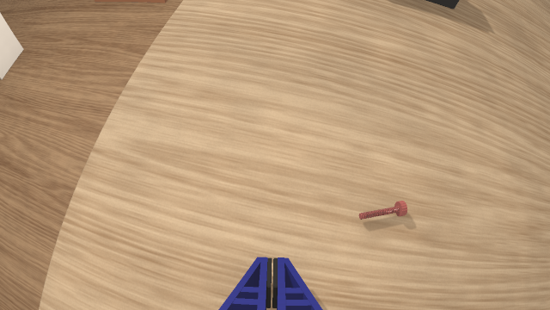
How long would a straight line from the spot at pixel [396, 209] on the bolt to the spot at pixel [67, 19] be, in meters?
1.738 meters.

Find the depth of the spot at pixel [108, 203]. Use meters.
0.115 meters.

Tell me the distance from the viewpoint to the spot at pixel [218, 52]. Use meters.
0.16 meters.

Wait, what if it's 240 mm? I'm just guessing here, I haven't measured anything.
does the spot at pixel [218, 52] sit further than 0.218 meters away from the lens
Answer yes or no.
No.

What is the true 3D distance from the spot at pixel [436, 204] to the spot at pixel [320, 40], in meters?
0.12 meters.

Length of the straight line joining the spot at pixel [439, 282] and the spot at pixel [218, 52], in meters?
0.172 meters.

